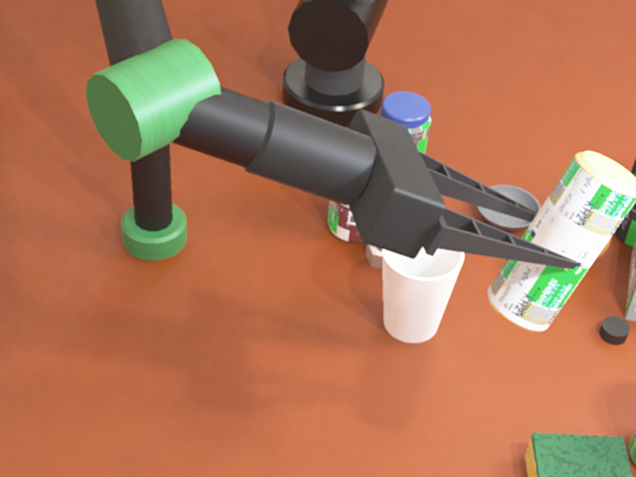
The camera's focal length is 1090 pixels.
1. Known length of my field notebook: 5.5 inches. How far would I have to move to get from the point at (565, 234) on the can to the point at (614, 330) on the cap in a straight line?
19.4 inches or so.
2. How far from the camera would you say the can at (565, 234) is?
Its depth is about 30.6 inches.
